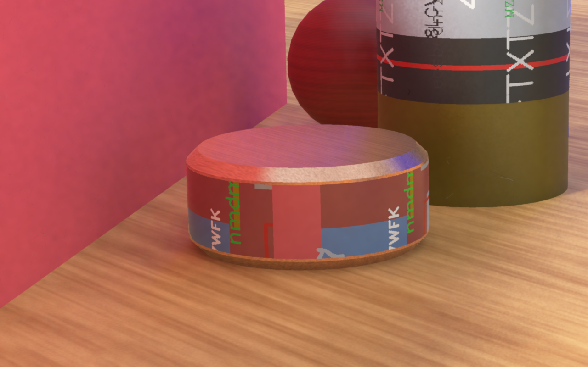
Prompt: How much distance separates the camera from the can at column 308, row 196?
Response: 21.7 inches.

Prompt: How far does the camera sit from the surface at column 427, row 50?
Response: 25 inches.

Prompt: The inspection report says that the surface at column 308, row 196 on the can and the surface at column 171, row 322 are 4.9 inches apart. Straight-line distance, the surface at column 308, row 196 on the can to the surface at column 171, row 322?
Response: 4.9 inches.

